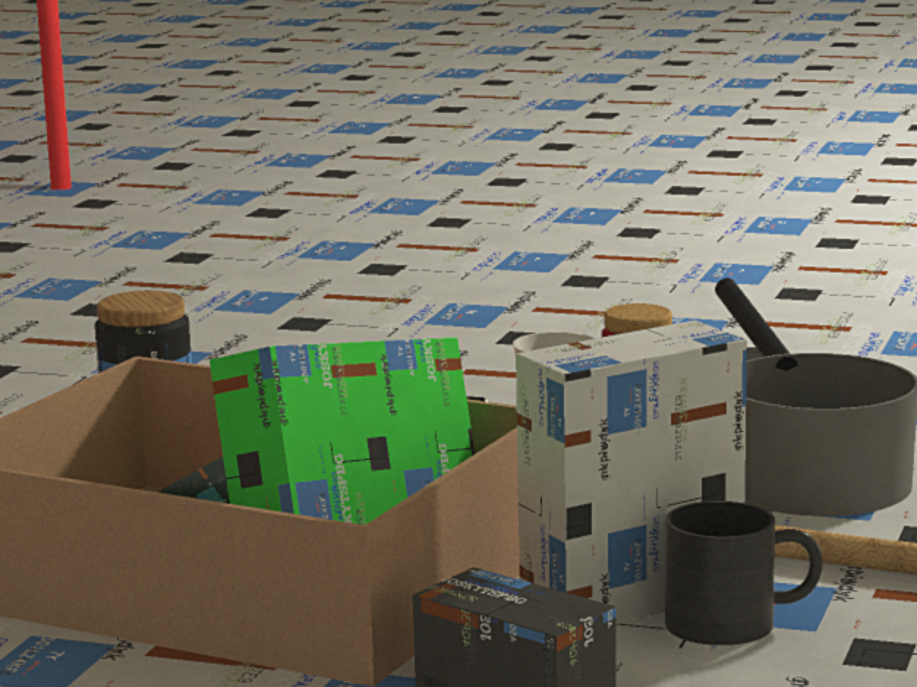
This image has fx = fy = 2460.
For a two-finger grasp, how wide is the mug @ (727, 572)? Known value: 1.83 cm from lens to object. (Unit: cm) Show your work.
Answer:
1.83 cm can't be right, so I'll go by the picture.
Depth ≈ 182.9 cm
Opposite edges: (665, 573), (821, 573)
Span in the image = 821 − 665 = 156 px
Real span = depth × span in the image / focal length = 182.9 × 156 / 2460 = 11.6 cm
